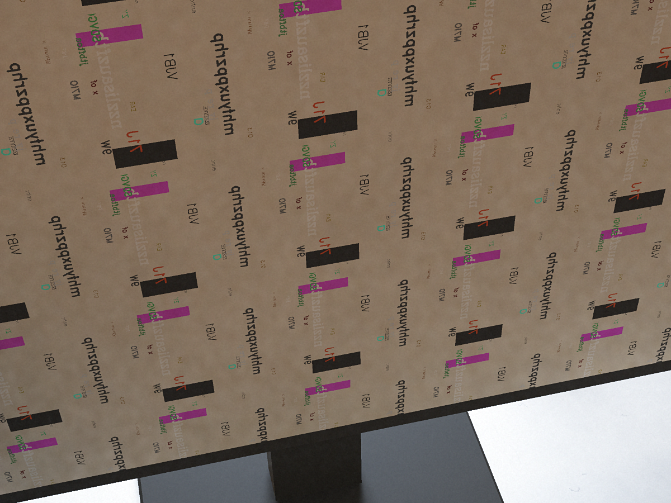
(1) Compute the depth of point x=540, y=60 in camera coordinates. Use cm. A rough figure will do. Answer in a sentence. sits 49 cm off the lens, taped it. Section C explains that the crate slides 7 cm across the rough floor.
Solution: Point x=540, y=60 sits 49 cm from the camera.
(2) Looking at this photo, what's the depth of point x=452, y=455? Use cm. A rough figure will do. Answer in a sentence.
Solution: Measured from the camera, point x=452, y=455 is 71 cm away.
